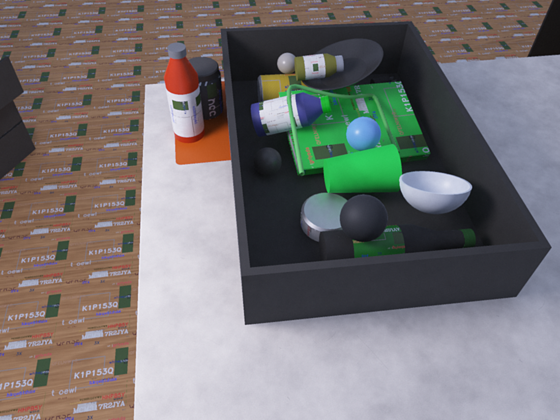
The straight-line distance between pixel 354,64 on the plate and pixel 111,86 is 1.88 m.
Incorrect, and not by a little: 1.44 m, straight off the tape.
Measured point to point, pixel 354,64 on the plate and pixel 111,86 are 1.44 m apart.
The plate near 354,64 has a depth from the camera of 0.72 m.
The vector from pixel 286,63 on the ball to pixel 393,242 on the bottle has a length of 0.33 m.
